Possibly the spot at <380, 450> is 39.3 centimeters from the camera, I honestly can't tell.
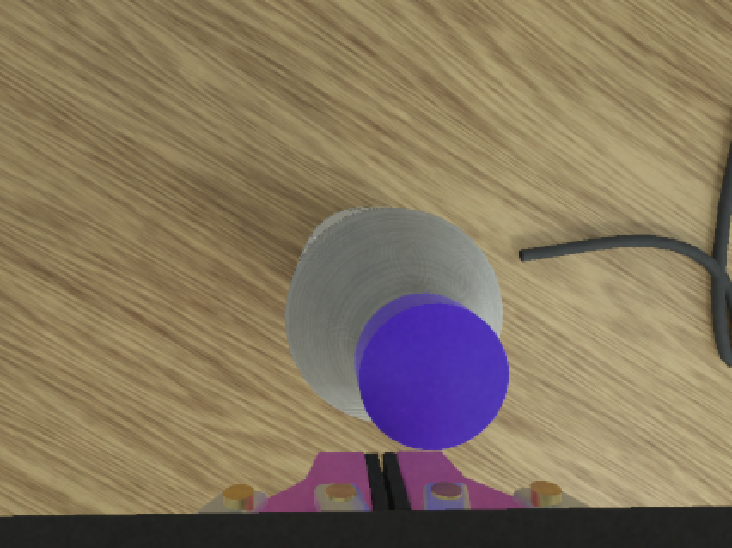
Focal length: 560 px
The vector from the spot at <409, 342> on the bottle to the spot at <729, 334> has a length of 29.5 centimeters.
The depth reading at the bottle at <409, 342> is 10.9 centimeters.
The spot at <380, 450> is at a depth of 31.8 centimeters.
